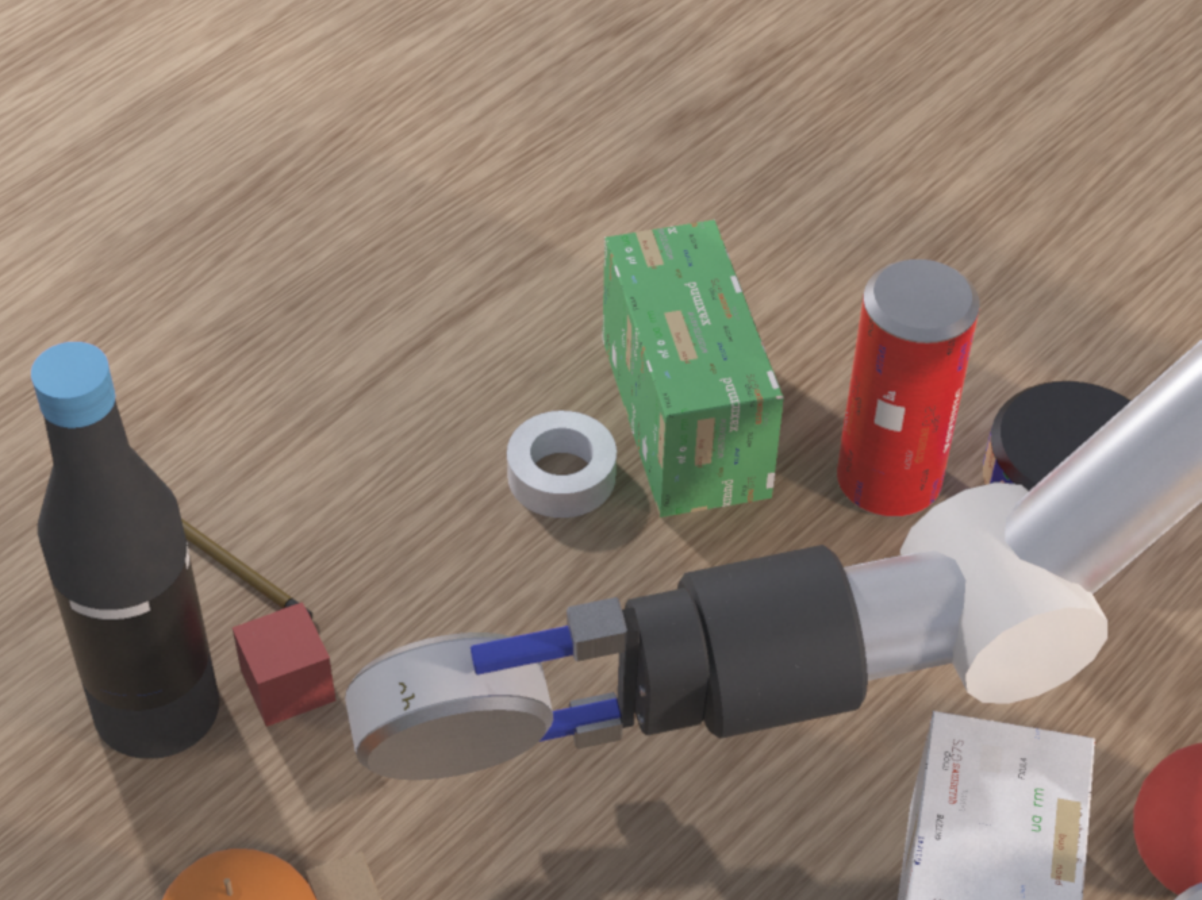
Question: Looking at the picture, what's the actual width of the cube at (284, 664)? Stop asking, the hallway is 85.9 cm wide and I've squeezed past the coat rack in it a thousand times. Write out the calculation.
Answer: Depth: about 101.2 cm
Endpoints: (245, 678), (325, 649)
Size in the image = sqrt((325 - 245)^2 + (678 - 649)^2) = 85 px
Focal length: about 2210 px
Real size = depth * size in the image / focal length = 101.2 * 85 / 2210 = 3.9 cm
